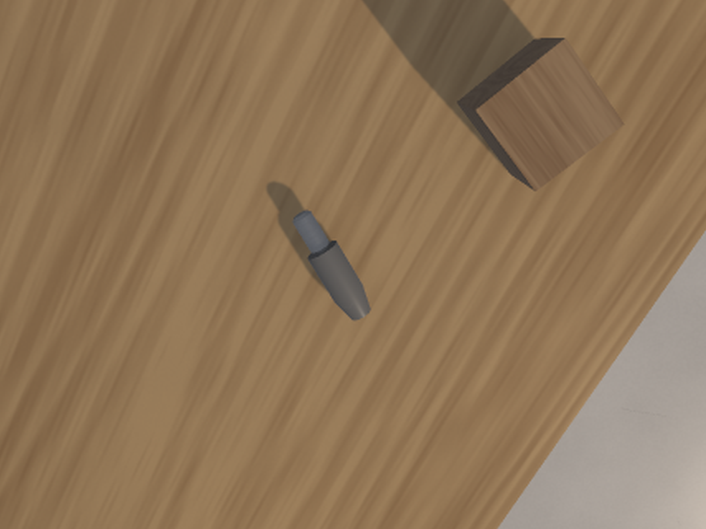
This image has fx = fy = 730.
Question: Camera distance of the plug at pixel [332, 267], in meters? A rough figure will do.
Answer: 0.19

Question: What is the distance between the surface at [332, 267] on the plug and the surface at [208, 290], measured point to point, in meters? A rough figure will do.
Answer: 0.04

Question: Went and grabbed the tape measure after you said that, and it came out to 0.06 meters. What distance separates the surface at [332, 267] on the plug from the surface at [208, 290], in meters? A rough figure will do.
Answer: 0.06

